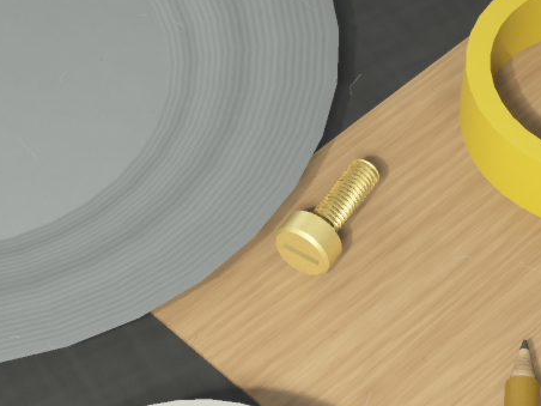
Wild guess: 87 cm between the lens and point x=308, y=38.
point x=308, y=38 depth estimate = 72.5 cm.
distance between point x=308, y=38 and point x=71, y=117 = 7.8 cm.
